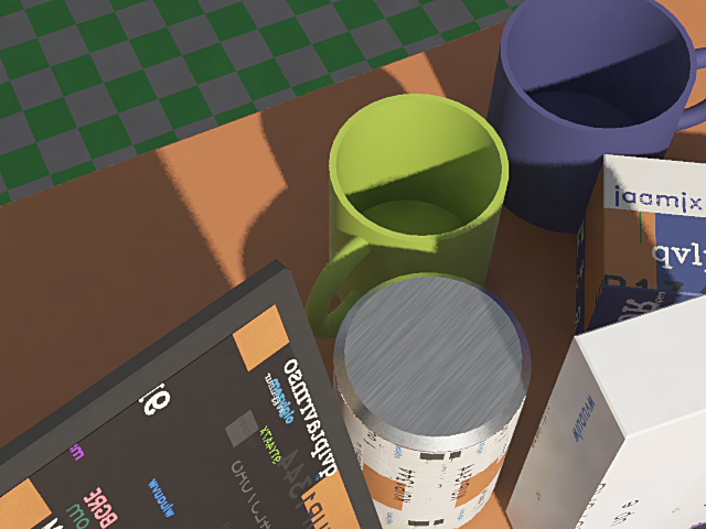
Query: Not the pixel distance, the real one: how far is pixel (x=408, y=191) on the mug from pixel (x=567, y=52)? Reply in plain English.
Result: It's about 11 centimetres.
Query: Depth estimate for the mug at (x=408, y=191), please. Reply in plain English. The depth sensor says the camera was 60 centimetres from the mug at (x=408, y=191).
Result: You said it's 60 centimetres.
